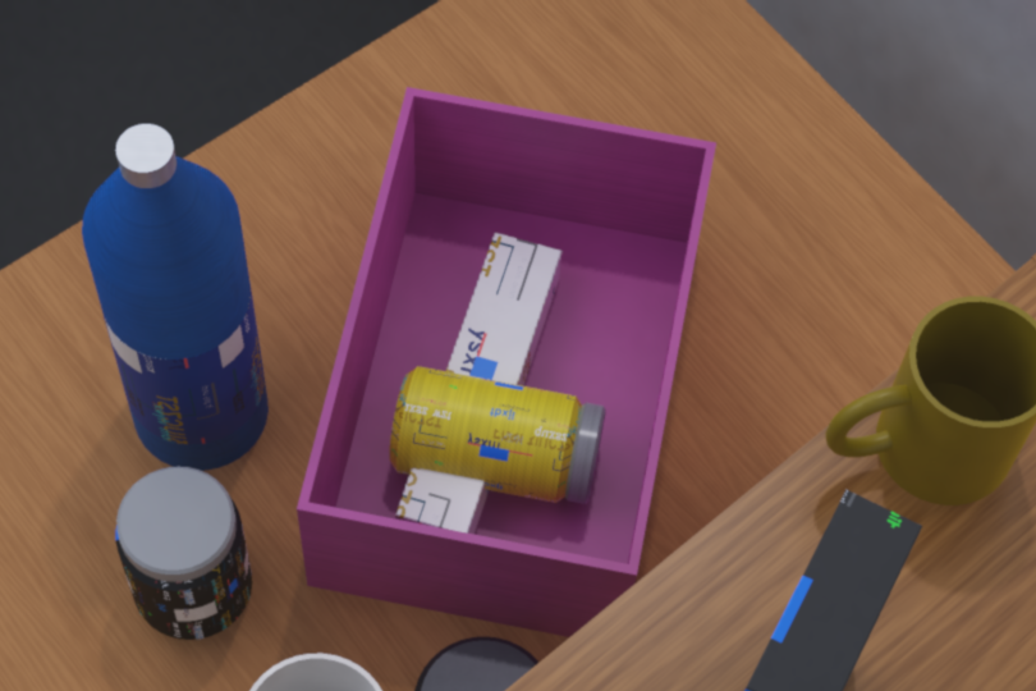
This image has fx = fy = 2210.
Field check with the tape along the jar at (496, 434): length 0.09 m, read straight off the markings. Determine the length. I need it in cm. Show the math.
Real size = 9.0 cm, as given
There's nothing to calculate: the length is 9.0 cm.
